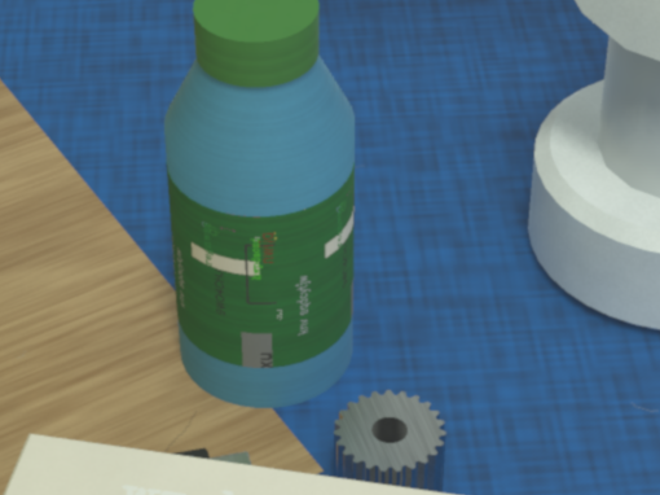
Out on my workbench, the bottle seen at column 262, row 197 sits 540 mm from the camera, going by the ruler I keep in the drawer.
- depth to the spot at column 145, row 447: 582 mm
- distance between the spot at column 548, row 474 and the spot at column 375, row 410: 57 mm
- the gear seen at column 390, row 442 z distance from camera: 564 mm
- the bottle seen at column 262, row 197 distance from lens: 540 mm
